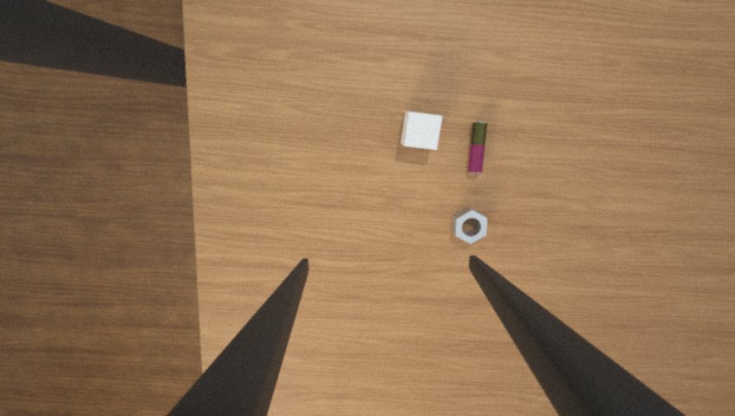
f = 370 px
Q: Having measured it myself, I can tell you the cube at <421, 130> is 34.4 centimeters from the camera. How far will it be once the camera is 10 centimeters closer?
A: 24.4 centimeters
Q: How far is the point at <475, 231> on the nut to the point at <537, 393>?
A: 23.5 centimeters
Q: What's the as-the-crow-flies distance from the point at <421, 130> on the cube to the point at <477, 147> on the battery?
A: 6.4 centimeters
